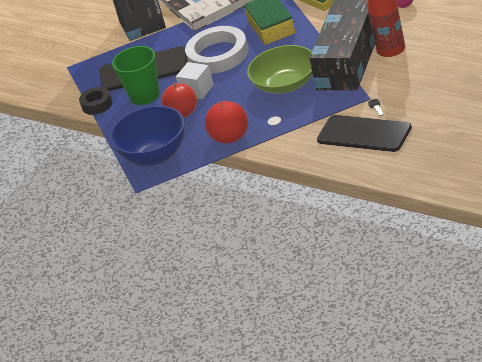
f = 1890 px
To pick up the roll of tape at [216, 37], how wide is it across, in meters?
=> 0.11
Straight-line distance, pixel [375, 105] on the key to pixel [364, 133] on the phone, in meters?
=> 0.08
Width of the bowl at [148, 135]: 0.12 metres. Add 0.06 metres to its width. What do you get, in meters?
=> 0.18
